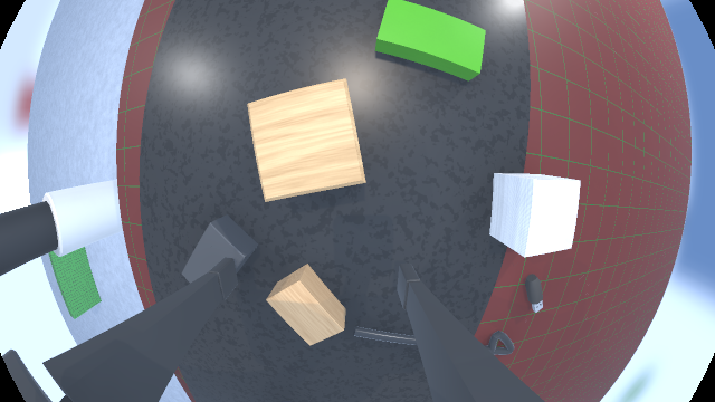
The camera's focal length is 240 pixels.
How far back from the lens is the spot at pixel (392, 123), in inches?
The camera is separated from the spot at pixel (392, 123) by 5.1 in.
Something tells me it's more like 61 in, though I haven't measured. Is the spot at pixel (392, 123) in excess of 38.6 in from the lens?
no
